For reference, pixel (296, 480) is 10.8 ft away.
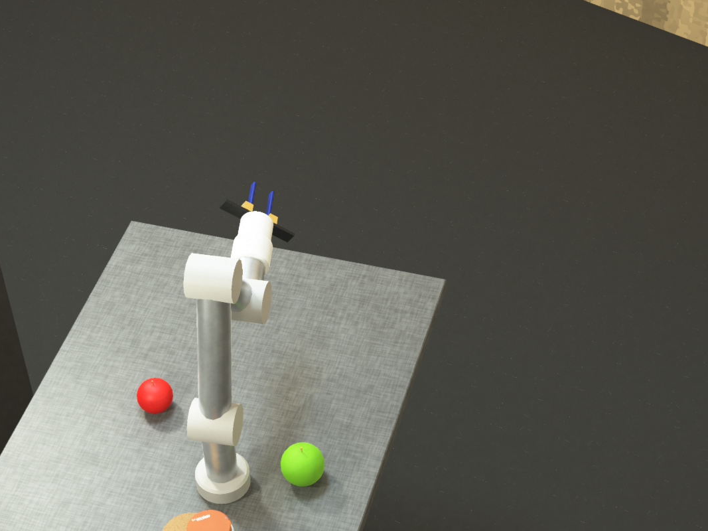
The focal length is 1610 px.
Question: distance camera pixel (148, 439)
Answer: approx. 11.3 ft

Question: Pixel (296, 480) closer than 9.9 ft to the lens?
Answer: nope

